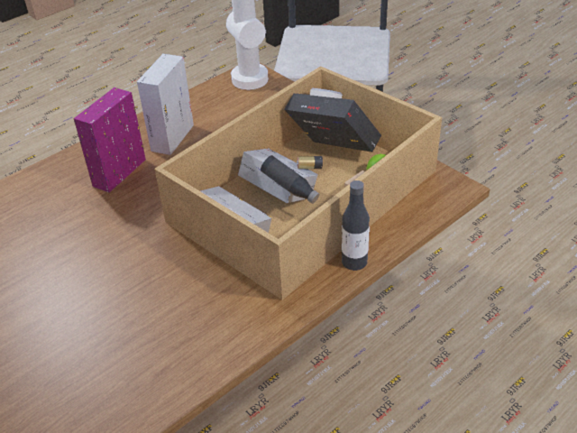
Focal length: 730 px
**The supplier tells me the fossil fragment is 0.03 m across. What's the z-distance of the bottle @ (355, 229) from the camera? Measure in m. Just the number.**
1.6

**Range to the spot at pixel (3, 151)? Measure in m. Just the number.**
3.3

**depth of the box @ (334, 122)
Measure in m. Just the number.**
1.87

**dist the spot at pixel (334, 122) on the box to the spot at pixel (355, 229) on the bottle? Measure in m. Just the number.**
0.38

